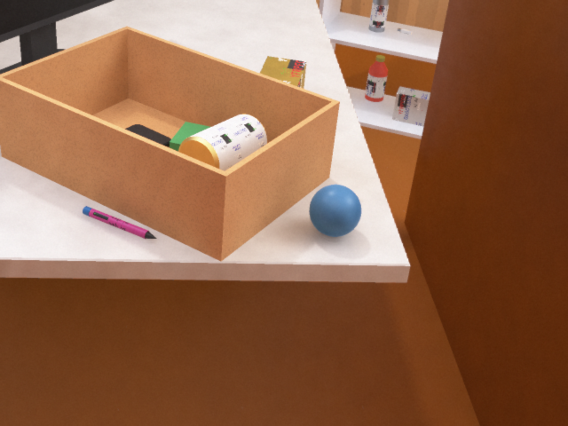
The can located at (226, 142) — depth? ~108.6 centimetres
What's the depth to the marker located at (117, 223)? ~104.5 centimetres
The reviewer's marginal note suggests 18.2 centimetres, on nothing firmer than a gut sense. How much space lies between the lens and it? ~104.5 centimetres
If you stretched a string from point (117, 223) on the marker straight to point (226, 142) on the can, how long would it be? ~17.4 centimetres
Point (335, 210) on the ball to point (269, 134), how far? ~23.1 centimetres
